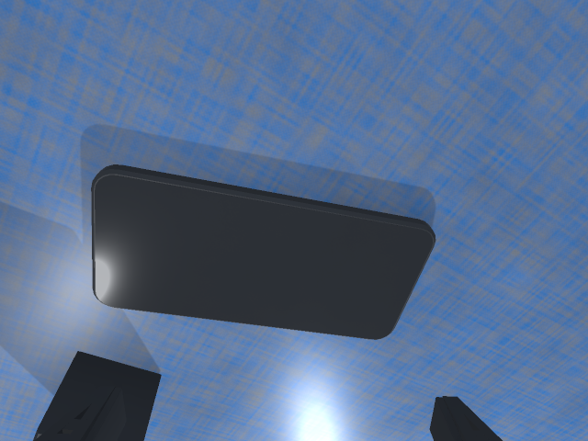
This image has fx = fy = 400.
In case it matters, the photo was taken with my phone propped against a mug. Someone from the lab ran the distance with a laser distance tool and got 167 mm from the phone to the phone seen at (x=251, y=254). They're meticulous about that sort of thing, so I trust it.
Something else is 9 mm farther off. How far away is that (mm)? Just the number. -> 176
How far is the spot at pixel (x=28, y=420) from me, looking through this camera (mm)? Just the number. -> 222
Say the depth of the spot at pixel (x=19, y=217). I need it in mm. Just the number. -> 160
